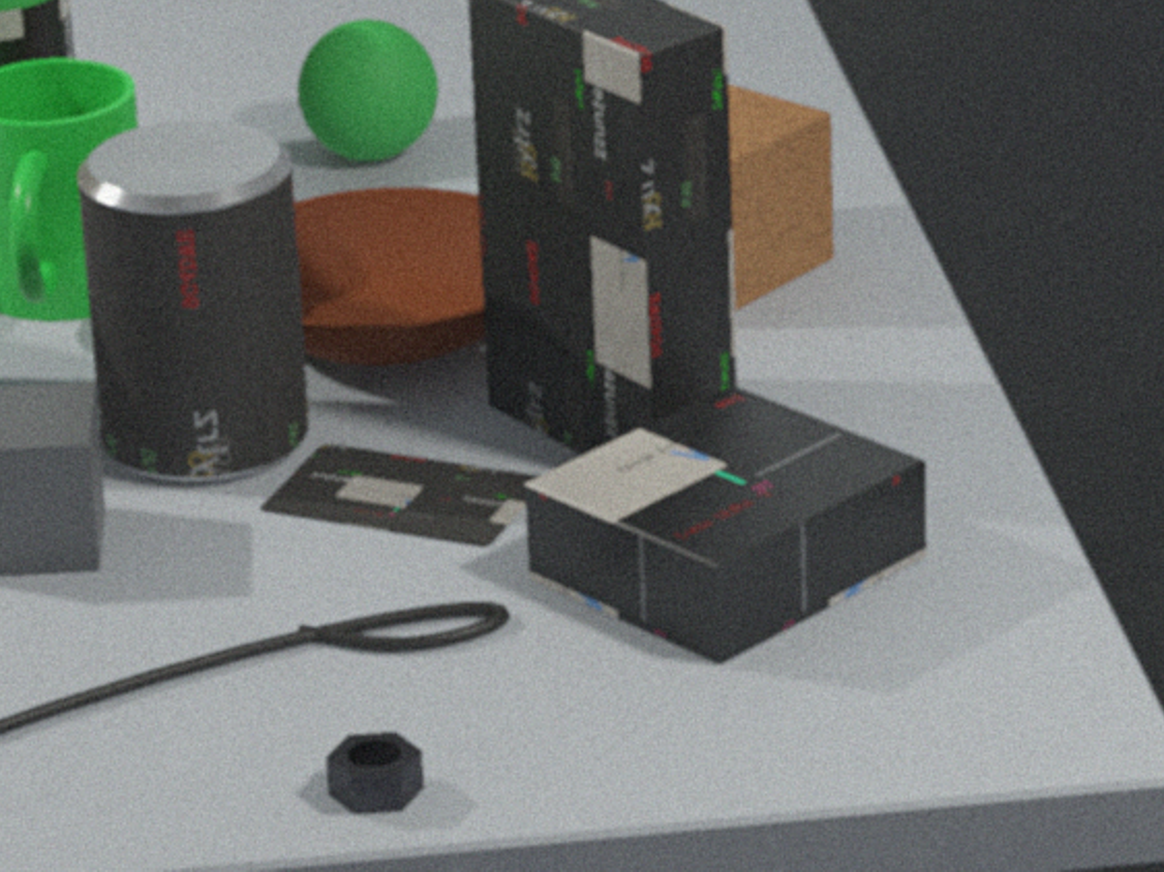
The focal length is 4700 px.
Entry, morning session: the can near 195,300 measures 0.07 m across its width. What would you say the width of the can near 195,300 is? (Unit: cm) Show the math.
True size ≈ 7.0 cm (as stated)
Answer: 7.0 cm
